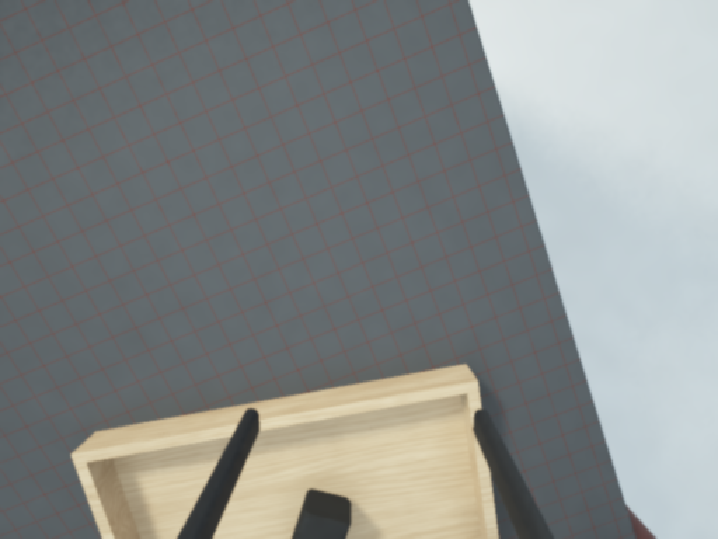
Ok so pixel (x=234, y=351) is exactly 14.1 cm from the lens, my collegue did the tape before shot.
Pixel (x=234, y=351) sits 14.1 cm from the camera.
